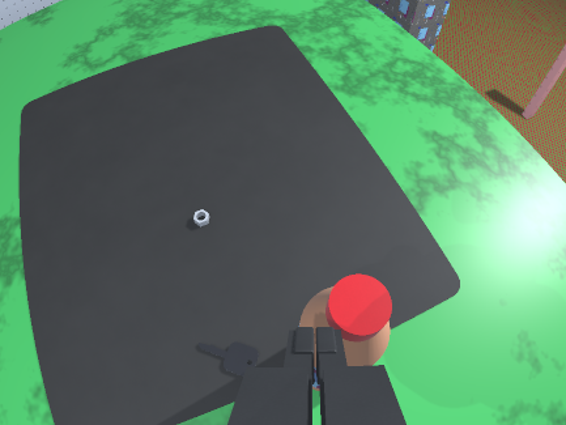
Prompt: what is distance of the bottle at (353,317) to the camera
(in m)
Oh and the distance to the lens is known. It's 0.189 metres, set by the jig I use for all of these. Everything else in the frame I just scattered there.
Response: 0.189 metres

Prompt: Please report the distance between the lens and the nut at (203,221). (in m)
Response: about 0.385 metres

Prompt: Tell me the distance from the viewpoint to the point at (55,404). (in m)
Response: about 0.292 metres

